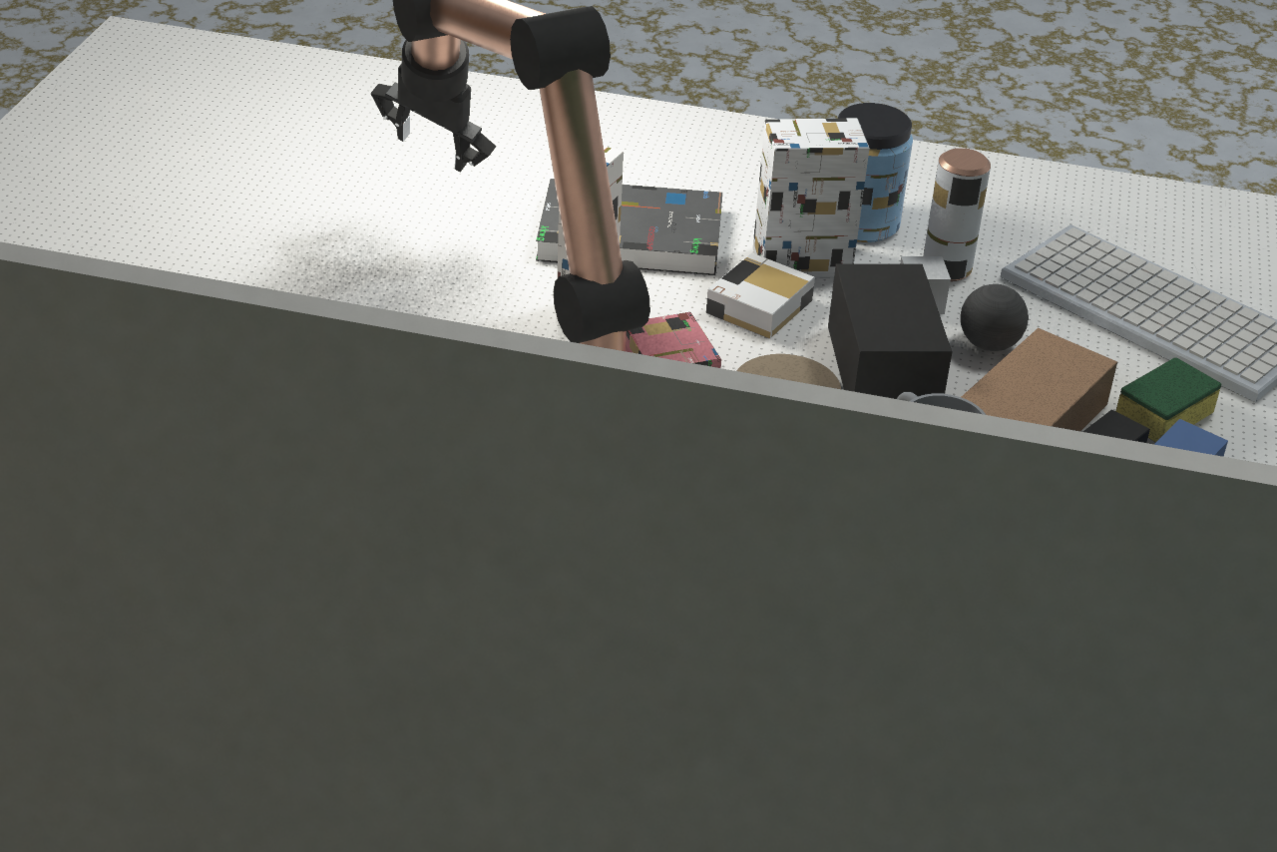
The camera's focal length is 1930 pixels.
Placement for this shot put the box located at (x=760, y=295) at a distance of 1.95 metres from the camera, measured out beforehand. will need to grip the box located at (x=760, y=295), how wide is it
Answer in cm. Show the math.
Distance ≈ 195.0 cm, as given
Opposite edges: (720, 279), (800, 311)
Apparent span = √((800 − 720)² + (311 − 279)²) = 86 px
Real span = distance × apparent span / focal length = 195.0 × 86 / 1930 = 8.7 cm
